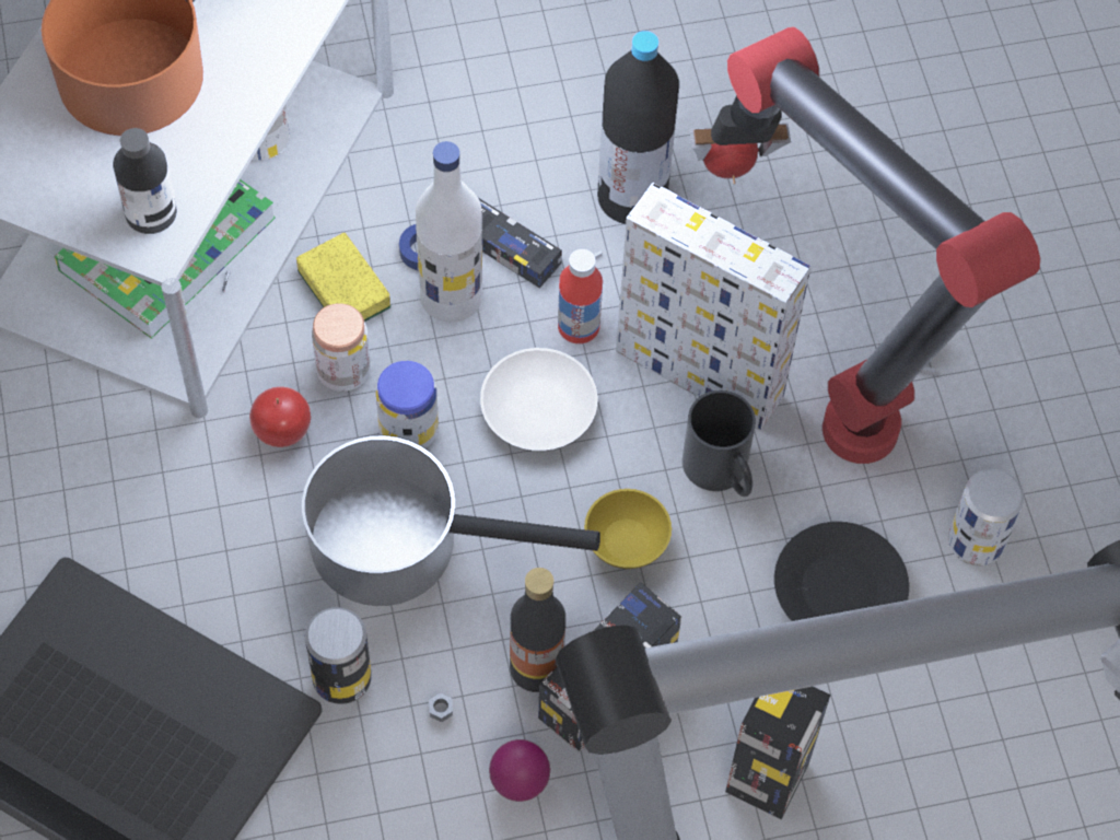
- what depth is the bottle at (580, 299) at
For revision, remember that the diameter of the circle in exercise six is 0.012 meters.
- Estimated at 2.8 meters.
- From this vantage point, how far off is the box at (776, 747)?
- I'd say 2.44 meters.
